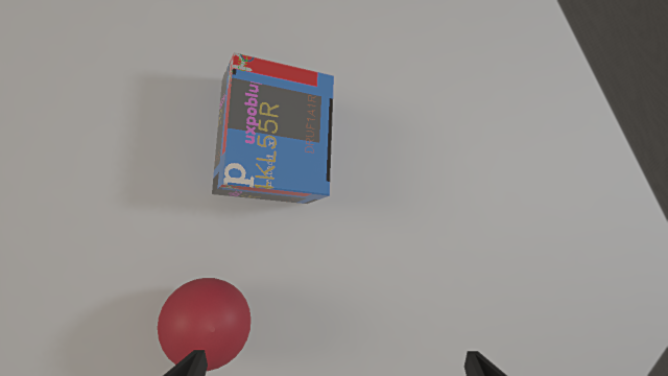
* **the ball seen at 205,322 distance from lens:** 19 cm.
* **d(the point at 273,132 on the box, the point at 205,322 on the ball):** 10 cm.
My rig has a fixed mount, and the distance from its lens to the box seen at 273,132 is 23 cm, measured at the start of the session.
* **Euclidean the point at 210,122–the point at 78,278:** 11 cm.
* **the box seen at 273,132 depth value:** 23 cm.
